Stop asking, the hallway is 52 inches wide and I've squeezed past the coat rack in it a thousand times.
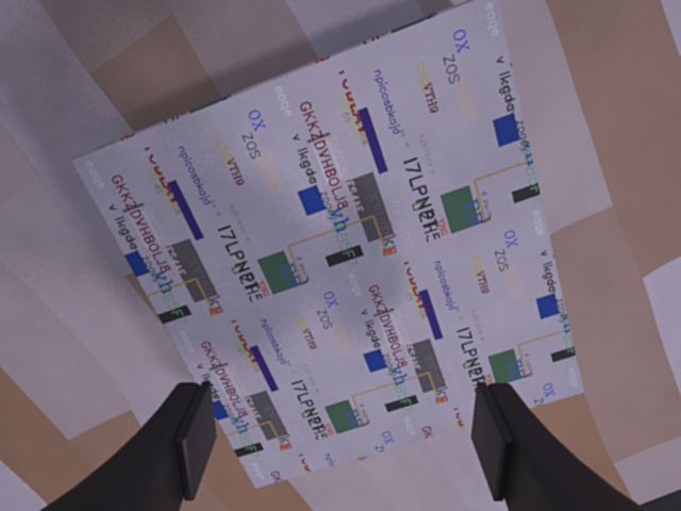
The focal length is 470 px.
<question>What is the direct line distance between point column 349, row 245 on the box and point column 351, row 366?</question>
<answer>Approximately 2 inches</answer>
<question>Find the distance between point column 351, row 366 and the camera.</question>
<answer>Approximately 7.2 inches</answer>
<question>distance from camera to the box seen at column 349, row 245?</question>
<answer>Approximately 6.5 inches</answer>
